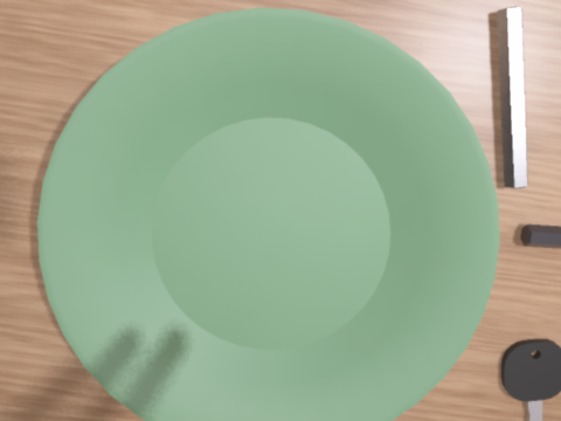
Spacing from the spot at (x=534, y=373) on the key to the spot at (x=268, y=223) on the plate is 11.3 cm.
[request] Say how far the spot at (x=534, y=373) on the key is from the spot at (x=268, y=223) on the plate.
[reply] 11.3 cm
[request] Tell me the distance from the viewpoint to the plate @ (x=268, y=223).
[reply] 18.1 cm
